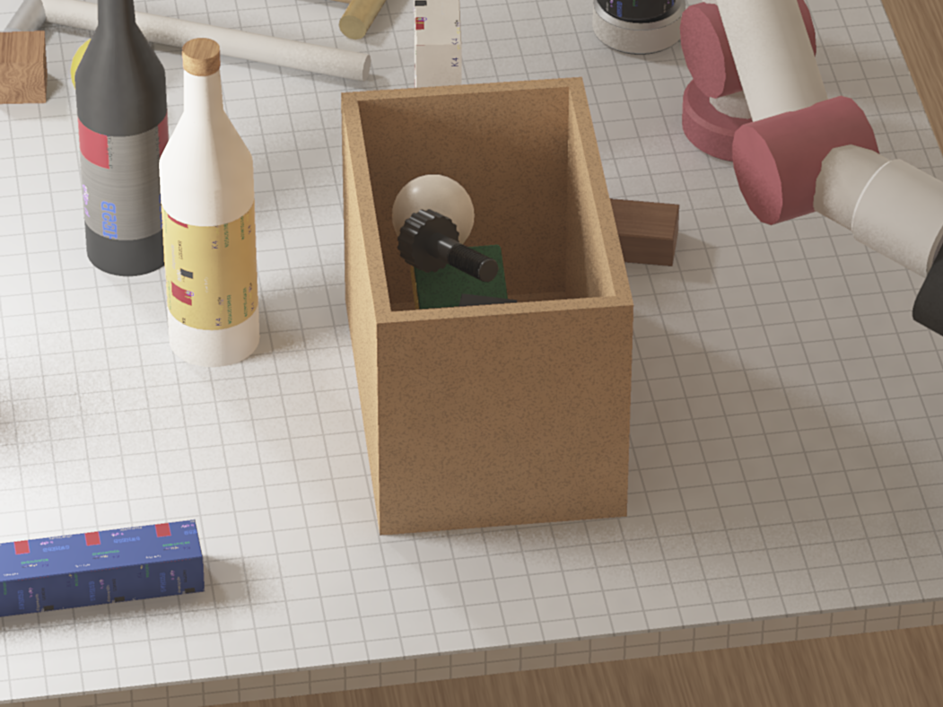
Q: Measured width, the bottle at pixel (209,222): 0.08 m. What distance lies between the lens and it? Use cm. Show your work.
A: Physical size ≈ 8.0 cm (your figure)
Edges: (161, 204), (254, 200)
Apparent size = √((254 - 161)² + (204 - 200)²) = 93 px
Focal length ≈ 4440 px
Depth = focal length × physical size / apparent size = 4440 × 8.0 / 93 = 381.9 cm
